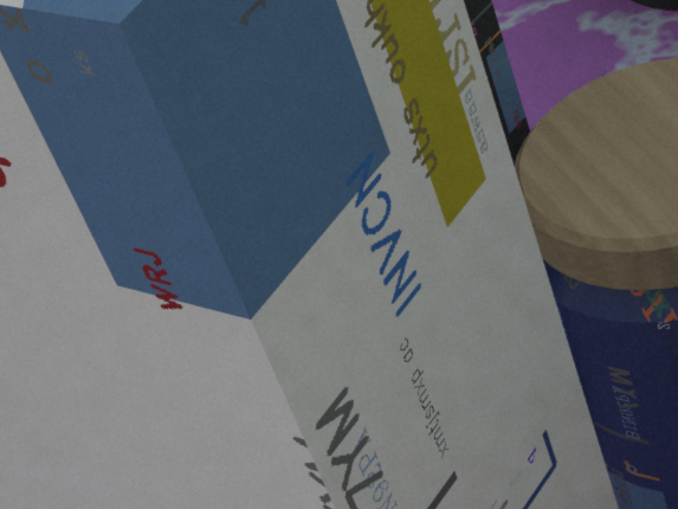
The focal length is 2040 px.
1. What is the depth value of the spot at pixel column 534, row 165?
0.454 m.
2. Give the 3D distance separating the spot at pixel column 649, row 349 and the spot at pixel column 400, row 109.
0.196 m.
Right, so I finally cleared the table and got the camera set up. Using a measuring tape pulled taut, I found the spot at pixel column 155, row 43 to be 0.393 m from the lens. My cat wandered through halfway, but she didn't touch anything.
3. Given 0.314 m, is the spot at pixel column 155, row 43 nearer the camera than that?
No.
